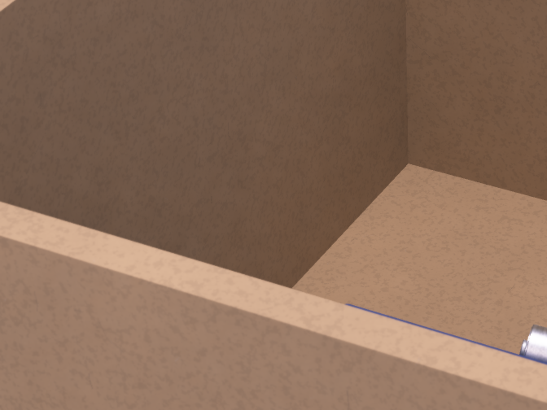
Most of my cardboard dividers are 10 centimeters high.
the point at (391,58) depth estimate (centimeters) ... 78.1
